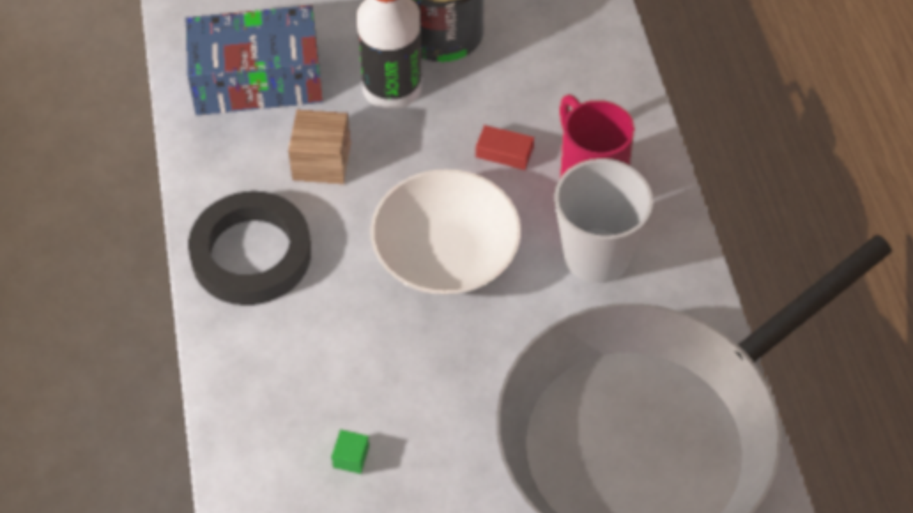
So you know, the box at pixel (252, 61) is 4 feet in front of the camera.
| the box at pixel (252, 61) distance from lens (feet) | 4 |
